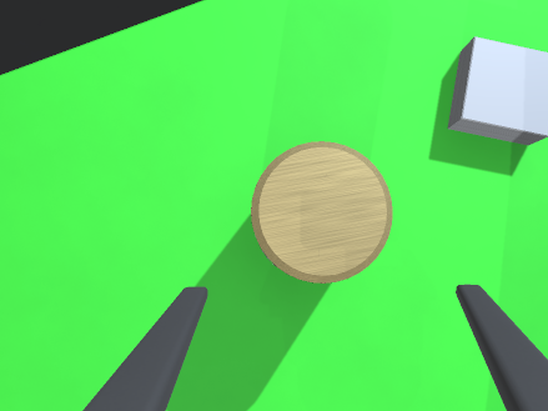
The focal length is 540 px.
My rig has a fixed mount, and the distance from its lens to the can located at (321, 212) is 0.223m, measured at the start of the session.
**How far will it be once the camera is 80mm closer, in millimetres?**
143mm

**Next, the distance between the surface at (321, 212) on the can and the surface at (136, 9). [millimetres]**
713mm

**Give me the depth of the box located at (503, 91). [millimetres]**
296mm

